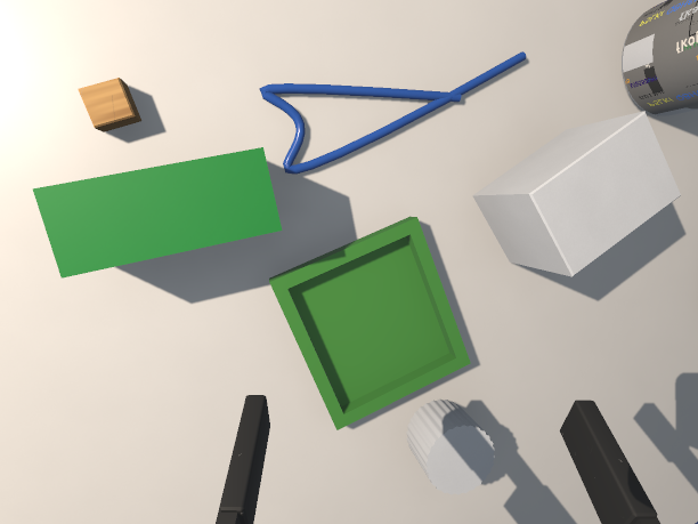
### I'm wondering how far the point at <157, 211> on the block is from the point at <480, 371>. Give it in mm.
210 mm

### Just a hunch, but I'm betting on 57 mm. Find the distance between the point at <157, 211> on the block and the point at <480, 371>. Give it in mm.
210 mm

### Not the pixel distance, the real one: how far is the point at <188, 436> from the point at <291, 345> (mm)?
76 mm

